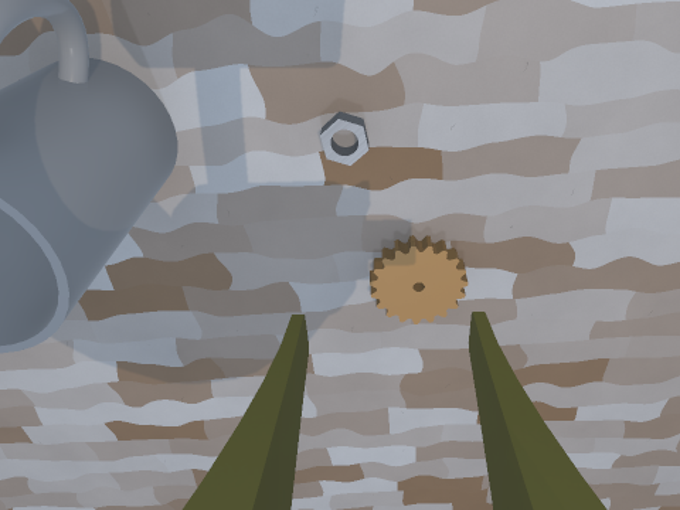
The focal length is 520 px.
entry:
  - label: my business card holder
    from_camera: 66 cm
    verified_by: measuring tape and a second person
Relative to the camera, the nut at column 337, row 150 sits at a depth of 23.5 cm.
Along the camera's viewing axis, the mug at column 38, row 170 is 15.7 cm out.
